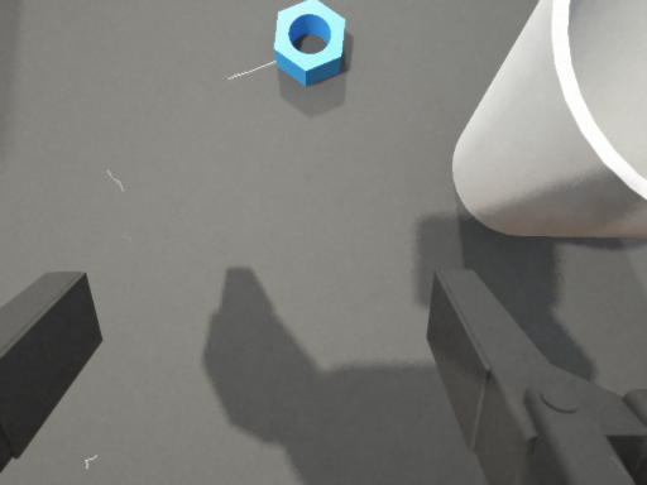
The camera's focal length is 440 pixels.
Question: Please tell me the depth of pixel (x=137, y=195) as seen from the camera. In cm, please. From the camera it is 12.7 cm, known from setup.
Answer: 12.7 cm.

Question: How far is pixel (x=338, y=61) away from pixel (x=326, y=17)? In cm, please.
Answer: Roughly 1.2 cm.

